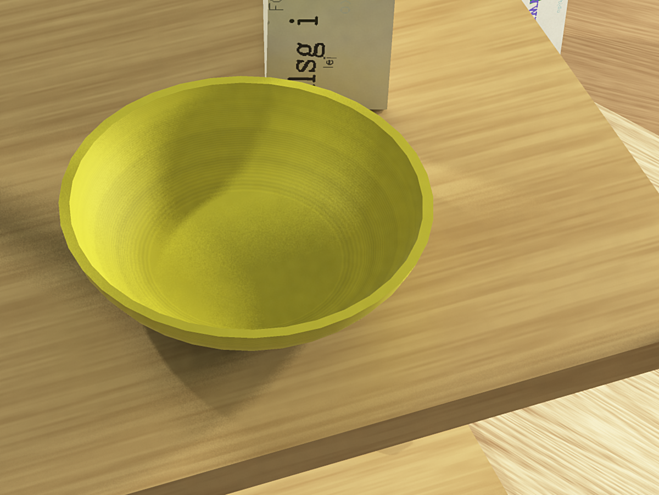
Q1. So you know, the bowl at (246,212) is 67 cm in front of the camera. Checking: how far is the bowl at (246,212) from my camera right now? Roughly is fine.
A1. 67 cm.

